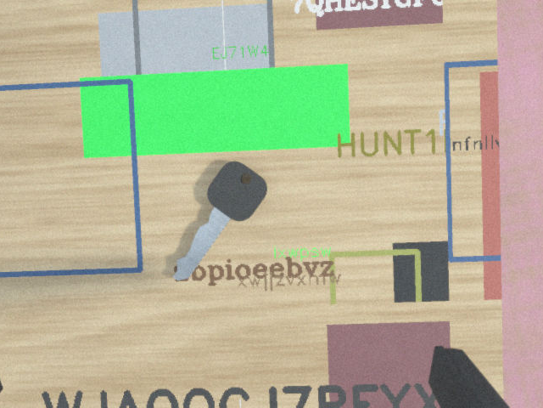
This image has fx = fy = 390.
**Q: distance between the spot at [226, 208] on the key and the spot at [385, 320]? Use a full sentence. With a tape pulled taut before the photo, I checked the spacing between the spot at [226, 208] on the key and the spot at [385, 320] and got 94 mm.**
The straight-line distance between the spot at [226, 208] on the key and the spot at [385, 320] is 94 mm.

